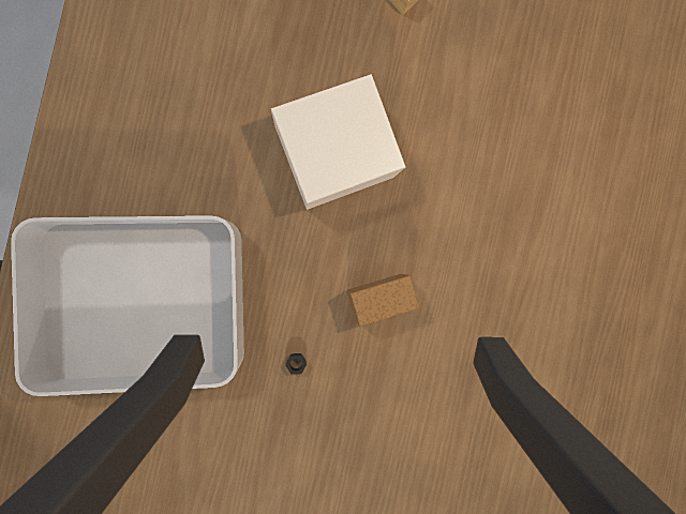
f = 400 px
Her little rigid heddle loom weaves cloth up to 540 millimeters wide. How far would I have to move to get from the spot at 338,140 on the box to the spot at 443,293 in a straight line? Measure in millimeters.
Just about 201 millimeters.
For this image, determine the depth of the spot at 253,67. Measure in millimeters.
Close to 422 millimeters.
